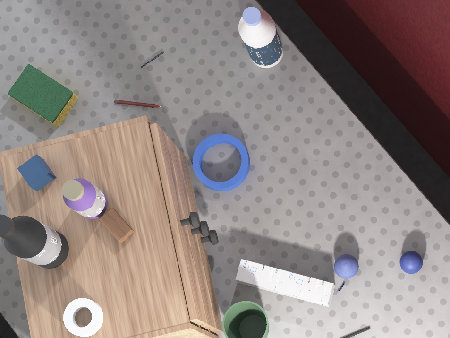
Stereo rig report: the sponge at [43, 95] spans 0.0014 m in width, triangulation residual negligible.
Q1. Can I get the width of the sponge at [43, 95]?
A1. I think there's been a mix-up: it looks like 0.07 m, not 0.0014 m.

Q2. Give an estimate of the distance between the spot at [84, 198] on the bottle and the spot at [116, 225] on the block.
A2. 0.09 m.

